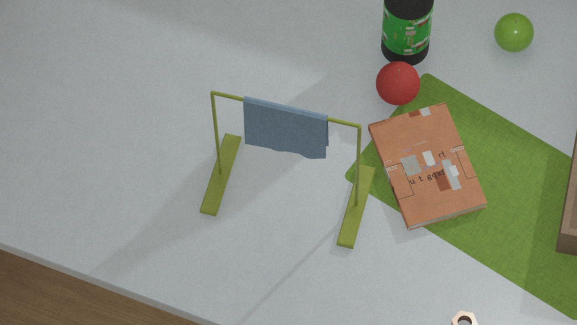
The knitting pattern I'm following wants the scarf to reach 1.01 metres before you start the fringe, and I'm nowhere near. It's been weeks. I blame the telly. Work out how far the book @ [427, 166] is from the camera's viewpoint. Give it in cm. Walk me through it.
Physical span ≈ 14.9 cm
Edges: (388, 181), (465, 150)
Apparent span = √((465 − 388)² + (181 − 150)²) = 83 px
Focal length ≈ 1710 px
Depth = focal length × physical span / apparent span = 1710 × 14.9 / 83 = 307.0 cm
